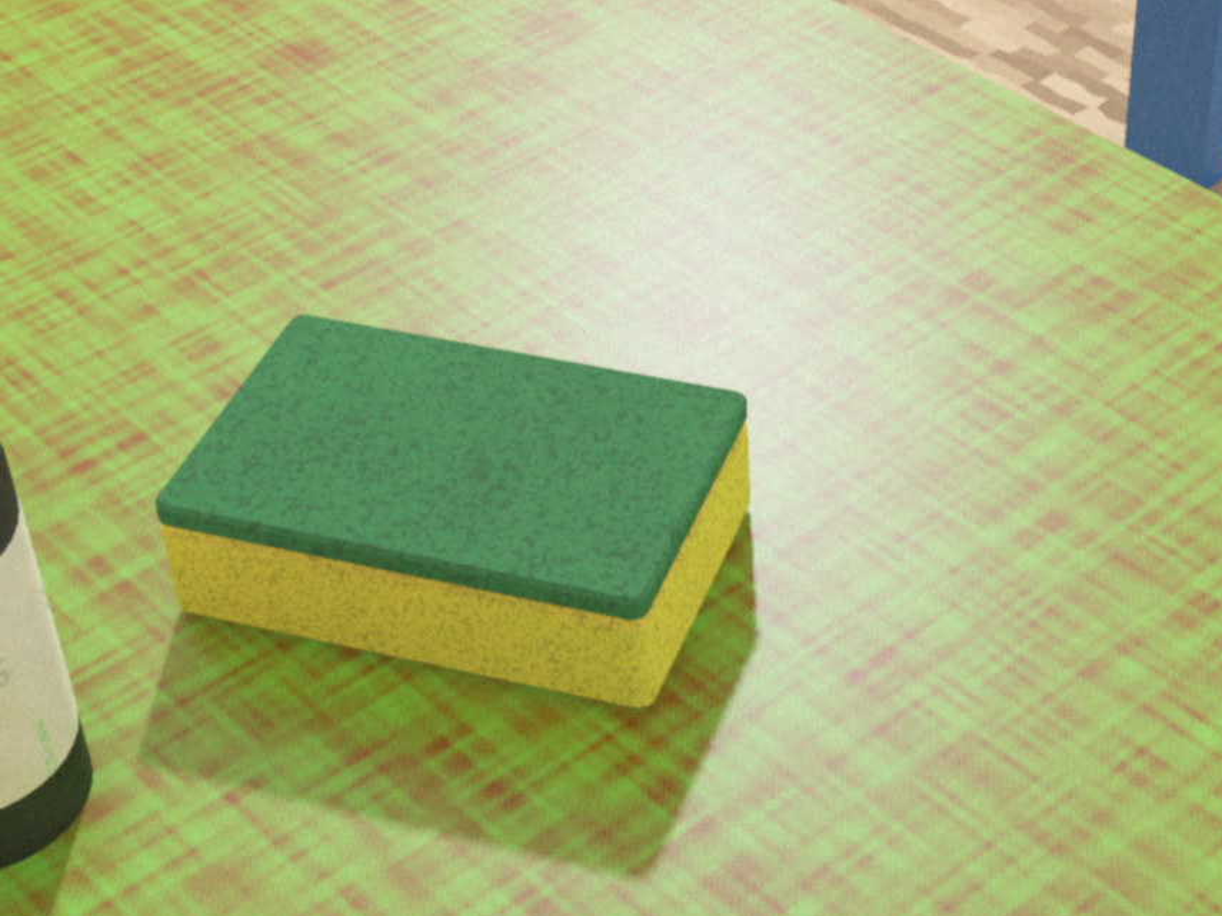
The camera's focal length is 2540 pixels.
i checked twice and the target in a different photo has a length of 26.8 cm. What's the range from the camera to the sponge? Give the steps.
Actual span ≈ 11.0 cm
Edge pixels: (196, 445), (724, 557)
Span in pixels = sqrt((724 - 196)^2 + (557 - 445)^2) = 540 px
Depth = focal length * actual span / span in pixels = 2540 * 11.0 / 540 = 51.7 cm
